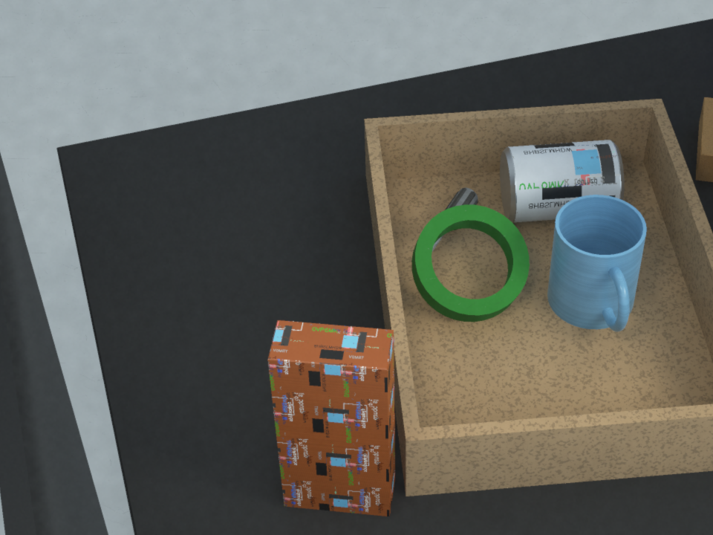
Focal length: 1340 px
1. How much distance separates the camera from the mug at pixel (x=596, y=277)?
It's 117.8 cm away.
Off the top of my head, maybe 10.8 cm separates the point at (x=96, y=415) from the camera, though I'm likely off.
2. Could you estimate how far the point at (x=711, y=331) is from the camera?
It's roughly 119.1 cm from the lens.
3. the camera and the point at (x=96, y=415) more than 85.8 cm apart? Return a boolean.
true
